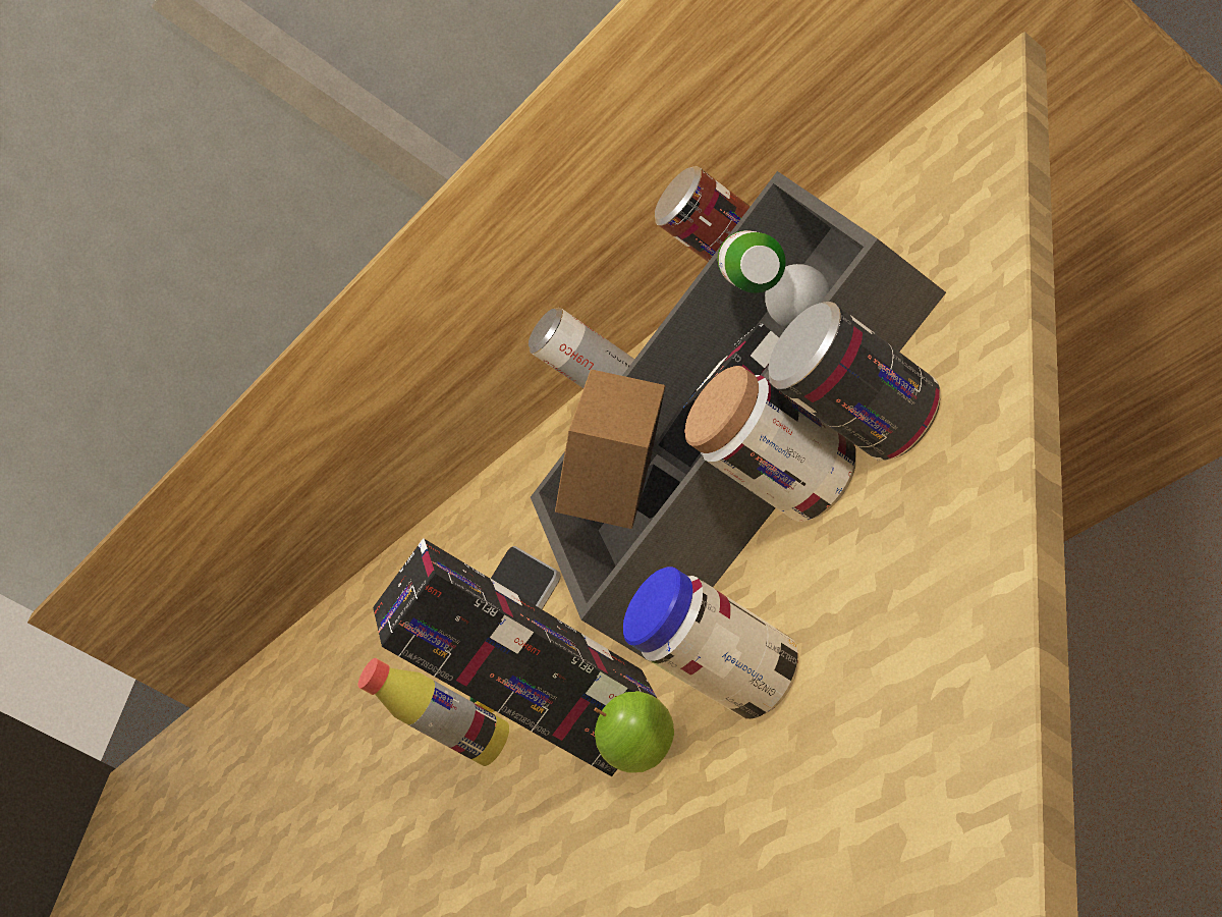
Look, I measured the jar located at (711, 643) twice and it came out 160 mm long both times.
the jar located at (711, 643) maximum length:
160 mm
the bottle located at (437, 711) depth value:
1834 mm
